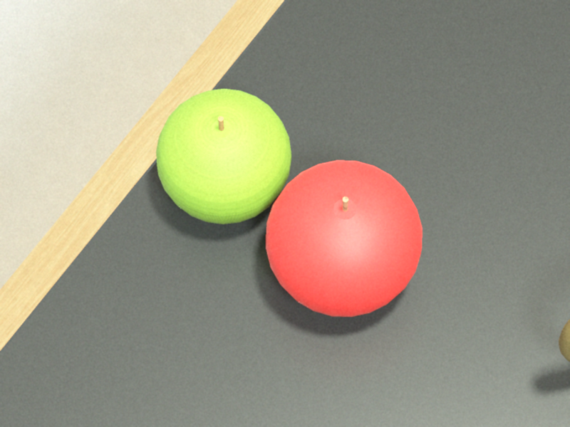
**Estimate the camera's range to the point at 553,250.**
1043 millimetres

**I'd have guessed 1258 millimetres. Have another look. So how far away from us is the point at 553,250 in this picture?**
1043 millimetres

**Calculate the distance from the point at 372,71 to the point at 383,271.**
135 millimetres

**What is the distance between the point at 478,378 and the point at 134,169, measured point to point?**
1117 millimetres

